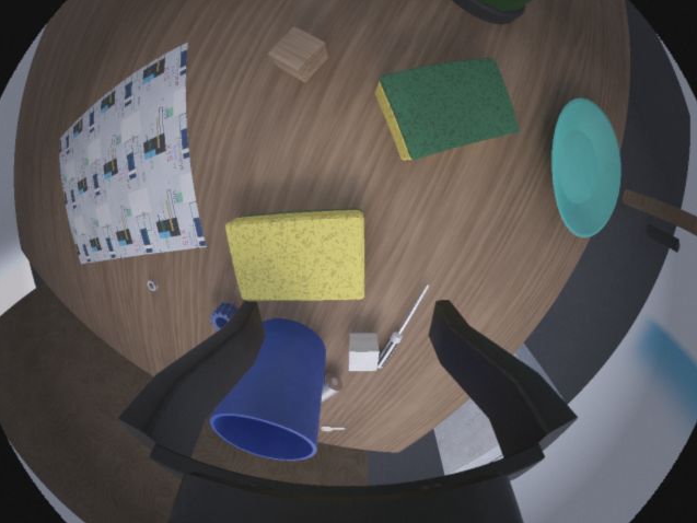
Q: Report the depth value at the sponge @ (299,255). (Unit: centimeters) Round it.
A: 18 centimeters from the camera.
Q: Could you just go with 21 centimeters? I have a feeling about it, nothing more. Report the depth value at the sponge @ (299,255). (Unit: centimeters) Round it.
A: That's 18 centimeters.
